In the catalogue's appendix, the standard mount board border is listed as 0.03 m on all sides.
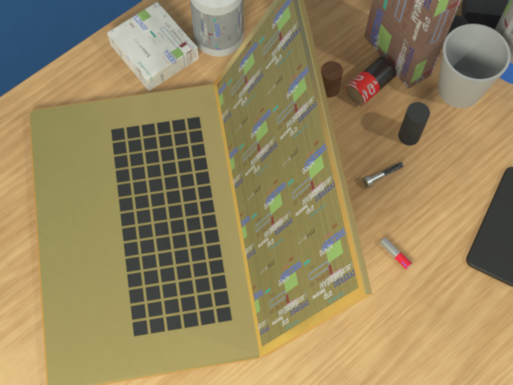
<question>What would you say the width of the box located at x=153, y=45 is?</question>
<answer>0.083 m.</answer>
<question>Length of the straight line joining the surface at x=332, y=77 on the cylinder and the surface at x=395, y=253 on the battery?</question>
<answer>0.23 m.</answer>
